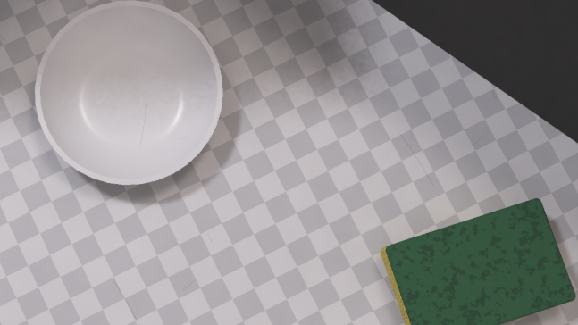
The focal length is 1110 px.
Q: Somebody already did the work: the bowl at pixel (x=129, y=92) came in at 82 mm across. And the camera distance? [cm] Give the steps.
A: Physical size ~ 8.2 cm, as given
Edge pixels: (62, 158), (194, 27)
Size in the image = sqrt((194 - 62)**2 + (158 - 27)**2) = 186 px
Depth = focal length * physical size / size in the image = 1110 * 8.2 / 186 = 48.9 cm
